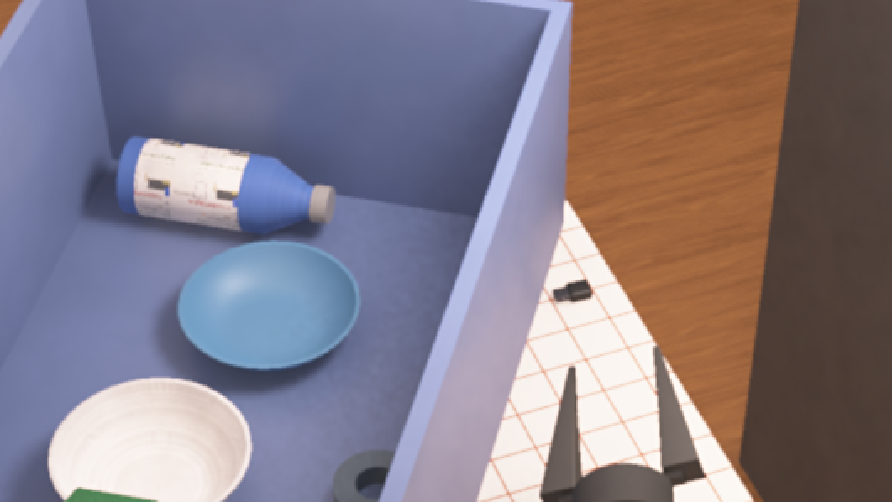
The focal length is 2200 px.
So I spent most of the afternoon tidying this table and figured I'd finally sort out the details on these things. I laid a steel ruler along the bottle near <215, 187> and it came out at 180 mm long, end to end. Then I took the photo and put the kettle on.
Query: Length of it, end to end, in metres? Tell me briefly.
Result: 0.18 m end to end.
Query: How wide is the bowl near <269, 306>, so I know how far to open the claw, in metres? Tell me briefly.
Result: 0.14 m
